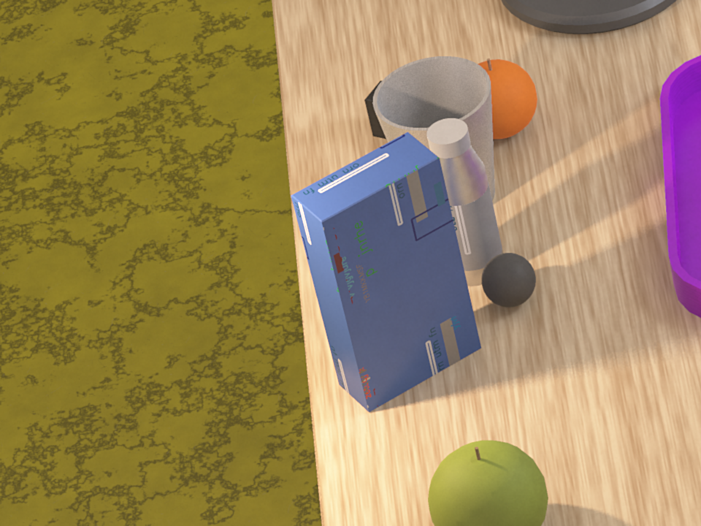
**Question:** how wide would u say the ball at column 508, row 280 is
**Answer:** 4 centimeters

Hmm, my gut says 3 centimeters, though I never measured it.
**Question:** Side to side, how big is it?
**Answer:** 4 centimeters

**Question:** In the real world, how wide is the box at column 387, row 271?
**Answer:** 11 centimeters

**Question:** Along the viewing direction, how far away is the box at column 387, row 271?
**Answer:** 274 centimeters

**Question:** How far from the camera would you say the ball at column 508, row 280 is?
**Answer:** 283 centimeters

